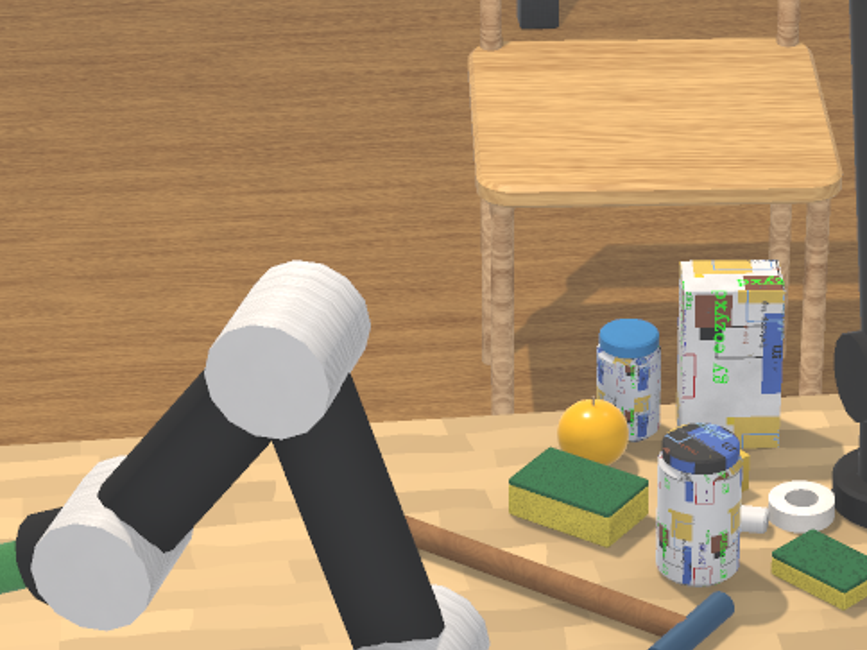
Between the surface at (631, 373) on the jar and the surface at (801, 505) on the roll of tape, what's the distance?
My estimate is 0.21 m.
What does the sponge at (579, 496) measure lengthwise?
I make the sponge at (579, 496) about 0.13 m.
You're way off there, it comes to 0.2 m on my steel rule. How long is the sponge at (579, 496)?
It's 0.2 m long.
